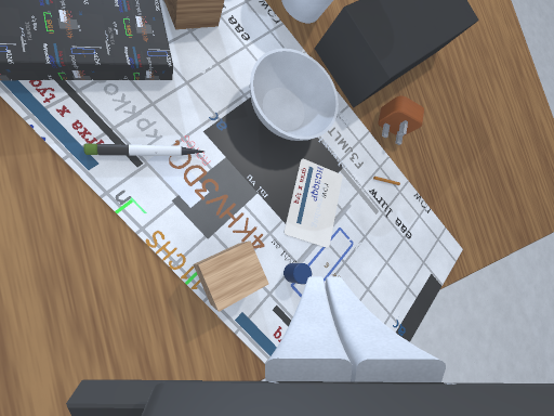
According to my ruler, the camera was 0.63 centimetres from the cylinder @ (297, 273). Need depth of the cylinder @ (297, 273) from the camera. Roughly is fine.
About 26 centimetres, going by the photo. Is 0.63 centimetres a typo?

